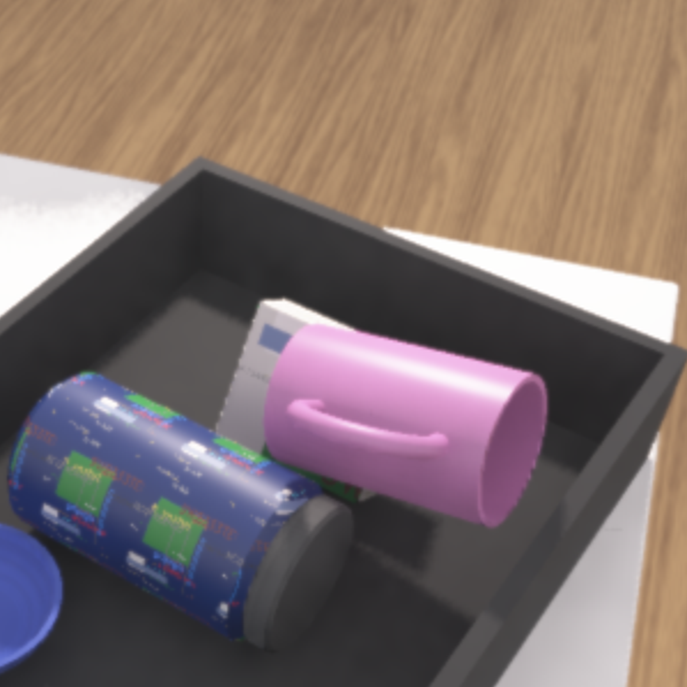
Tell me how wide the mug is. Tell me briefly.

The span of the mug from edge to edge is 2.6 inches.

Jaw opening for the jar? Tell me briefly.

The jar has a width of 3.1 inches.

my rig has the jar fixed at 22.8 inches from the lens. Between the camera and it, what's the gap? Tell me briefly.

The jar has a depth from the camera of 22.8 inches.

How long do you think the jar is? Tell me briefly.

The true length of the jar, not its pixel size, is 6.5 inches.

